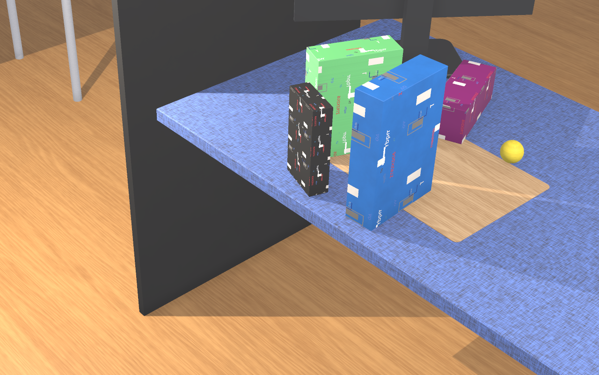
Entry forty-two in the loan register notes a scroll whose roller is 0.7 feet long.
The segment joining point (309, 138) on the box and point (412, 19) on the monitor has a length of 1.7 feet.
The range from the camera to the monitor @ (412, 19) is 6.4 feet.
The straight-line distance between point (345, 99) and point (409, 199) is 0.7 feet.
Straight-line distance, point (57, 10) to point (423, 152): 8 feet.
